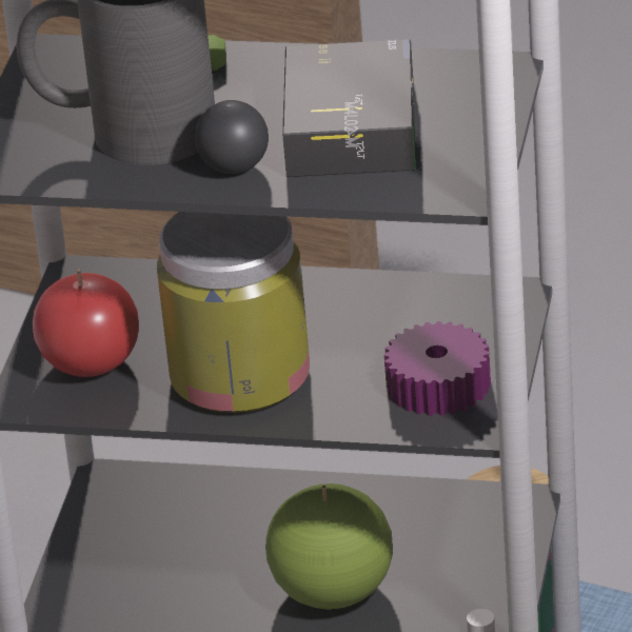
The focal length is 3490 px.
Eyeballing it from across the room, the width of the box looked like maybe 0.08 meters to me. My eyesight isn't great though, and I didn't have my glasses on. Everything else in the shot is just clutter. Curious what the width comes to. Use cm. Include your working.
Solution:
Depth ~ 188.2 cm
Edge pixels: (283, 111), (413, 104)
Size in pixels = sqrt((413 - 283)**2 + (111 - 104)**2) = 130 px
Physical size = depth * size in pixels / focal length = 188.2 * 130 / 3490 = 7.0 cm
